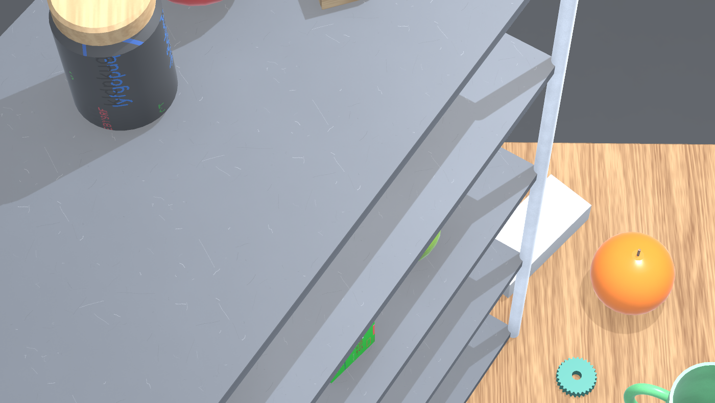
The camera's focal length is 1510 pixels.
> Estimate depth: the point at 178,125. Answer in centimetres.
86.1
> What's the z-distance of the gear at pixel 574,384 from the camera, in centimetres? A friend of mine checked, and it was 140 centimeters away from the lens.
140
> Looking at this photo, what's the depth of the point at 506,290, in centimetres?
144.4
